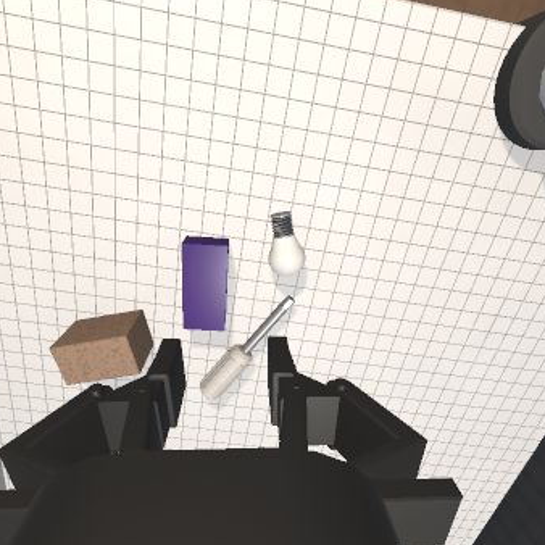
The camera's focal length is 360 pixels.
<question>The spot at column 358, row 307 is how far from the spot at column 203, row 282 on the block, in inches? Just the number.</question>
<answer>5.6</answer>
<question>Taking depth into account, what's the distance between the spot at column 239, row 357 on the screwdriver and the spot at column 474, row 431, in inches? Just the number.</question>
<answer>11.1</answer>
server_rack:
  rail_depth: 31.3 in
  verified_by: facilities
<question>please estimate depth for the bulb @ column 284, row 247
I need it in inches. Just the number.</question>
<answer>11.2</answer>
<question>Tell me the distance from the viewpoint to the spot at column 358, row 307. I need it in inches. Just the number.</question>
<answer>13.1</answer>
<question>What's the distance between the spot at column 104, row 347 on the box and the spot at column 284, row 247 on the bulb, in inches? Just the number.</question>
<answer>6.3</answer>
